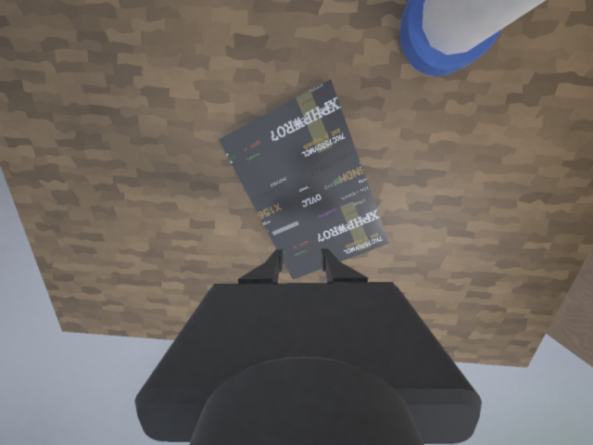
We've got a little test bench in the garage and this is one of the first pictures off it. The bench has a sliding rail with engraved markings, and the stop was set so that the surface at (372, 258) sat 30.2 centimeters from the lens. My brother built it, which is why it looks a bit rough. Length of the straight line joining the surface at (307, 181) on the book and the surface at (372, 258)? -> I get 15.2 centimeters.
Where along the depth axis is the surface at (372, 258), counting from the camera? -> It's 30.2 centimeters away.
